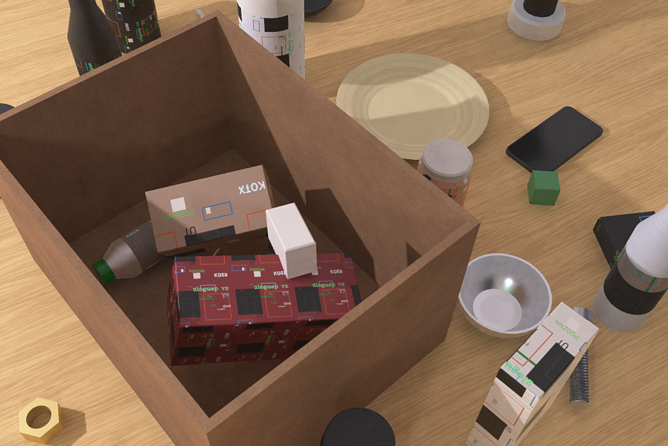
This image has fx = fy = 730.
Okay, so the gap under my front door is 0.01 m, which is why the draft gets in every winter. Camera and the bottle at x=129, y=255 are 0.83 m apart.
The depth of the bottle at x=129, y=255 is 0.83 m.
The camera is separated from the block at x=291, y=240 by 0.66 m.
